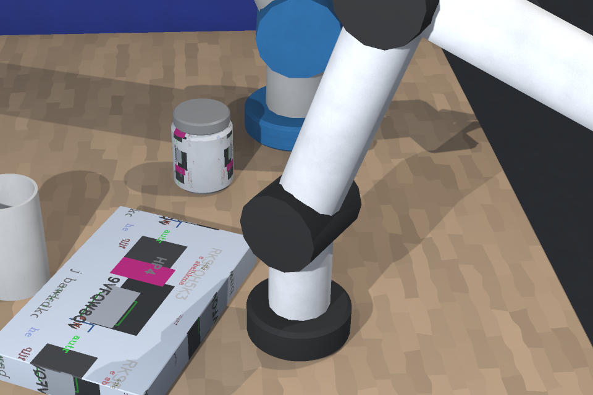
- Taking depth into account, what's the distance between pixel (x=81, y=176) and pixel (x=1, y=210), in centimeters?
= 25.9
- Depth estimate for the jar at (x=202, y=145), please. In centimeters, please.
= 112.4
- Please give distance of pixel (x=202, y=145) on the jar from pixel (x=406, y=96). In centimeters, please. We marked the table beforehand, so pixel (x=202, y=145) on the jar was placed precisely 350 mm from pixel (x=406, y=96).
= 35
